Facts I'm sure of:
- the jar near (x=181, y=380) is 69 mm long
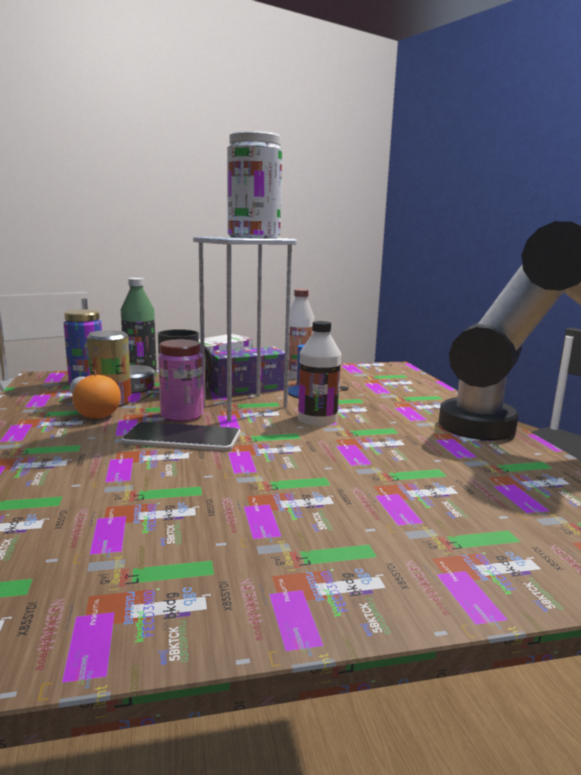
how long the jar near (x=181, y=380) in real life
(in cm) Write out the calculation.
Real size = 6.9 cm (as stated)
So the length is 6.9 cm.
